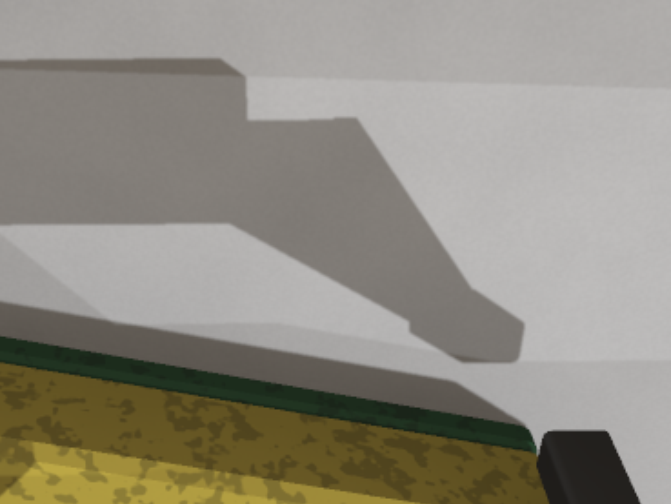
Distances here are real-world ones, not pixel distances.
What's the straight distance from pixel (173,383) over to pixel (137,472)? about 2 cm
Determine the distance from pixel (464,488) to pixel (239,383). about 4 cm
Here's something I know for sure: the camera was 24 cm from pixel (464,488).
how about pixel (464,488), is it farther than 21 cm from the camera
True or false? true
